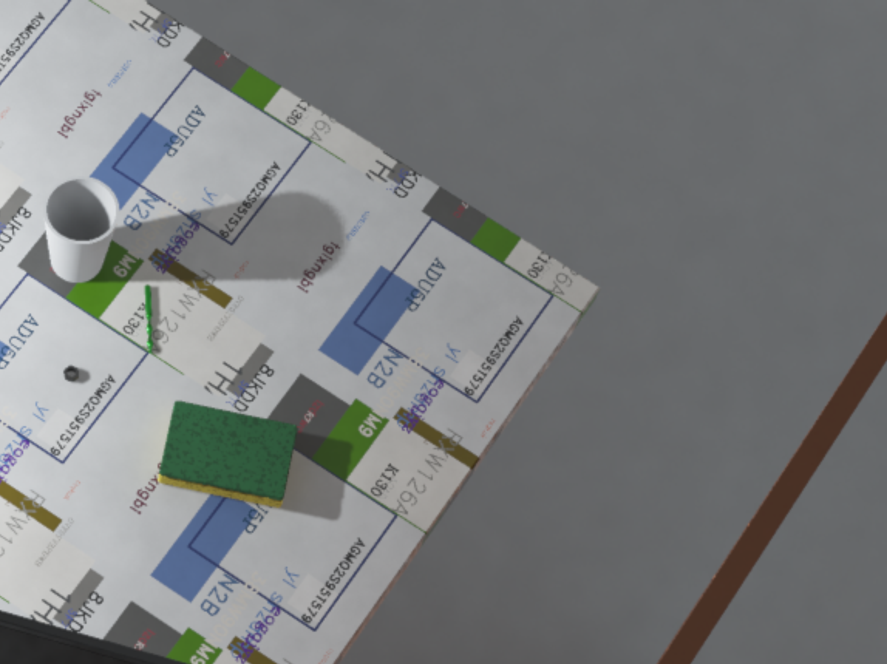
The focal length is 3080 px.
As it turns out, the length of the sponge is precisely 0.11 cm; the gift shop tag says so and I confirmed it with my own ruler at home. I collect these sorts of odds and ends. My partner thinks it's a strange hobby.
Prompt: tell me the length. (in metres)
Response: That 0.11 cm doesn't fit this picture. I'd estimate 0.11m.

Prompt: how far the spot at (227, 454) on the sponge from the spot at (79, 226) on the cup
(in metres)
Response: 0.26m.

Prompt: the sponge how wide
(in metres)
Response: 0.08m.

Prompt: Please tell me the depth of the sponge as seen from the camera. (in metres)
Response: 2.73m.

